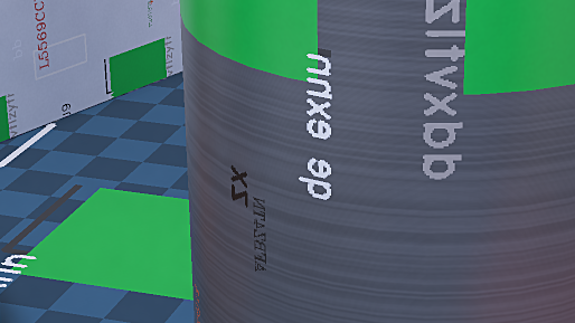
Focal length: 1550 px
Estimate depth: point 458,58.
213 mm, roughly.
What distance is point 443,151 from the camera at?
Depth: 219 mm.
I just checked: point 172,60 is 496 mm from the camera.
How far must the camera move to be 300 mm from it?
That would be 196 mm.
